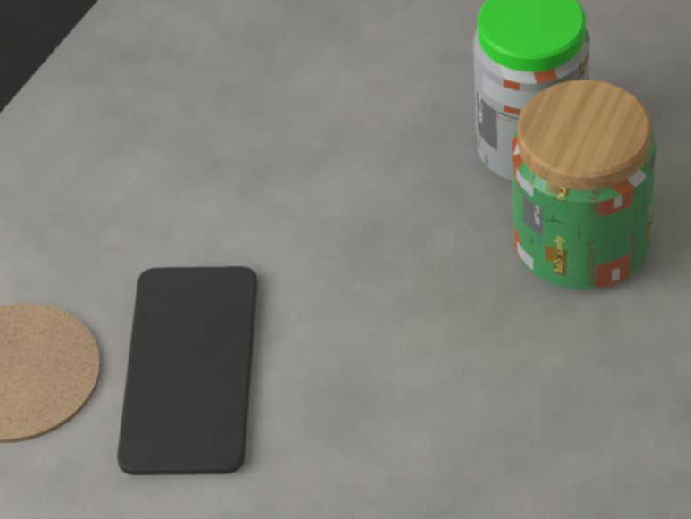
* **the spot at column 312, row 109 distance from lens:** 5.2ft
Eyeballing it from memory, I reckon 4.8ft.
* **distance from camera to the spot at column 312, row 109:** 5.2ft
